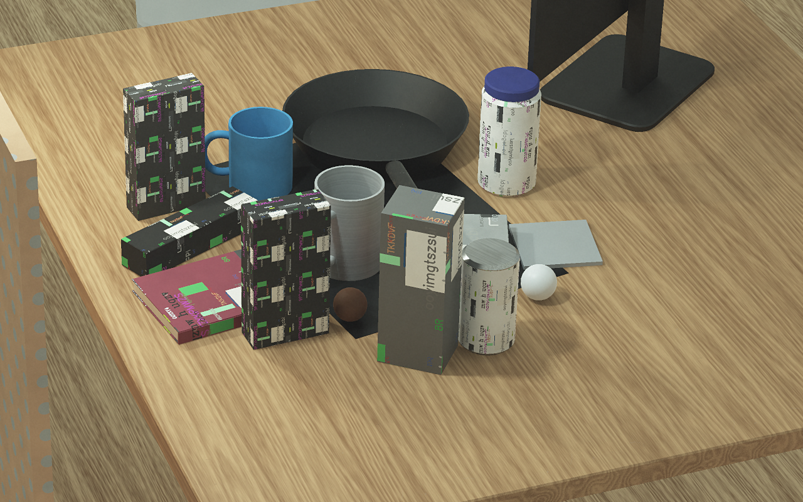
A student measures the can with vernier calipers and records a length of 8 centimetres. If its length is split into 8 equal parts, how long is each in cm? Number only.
1
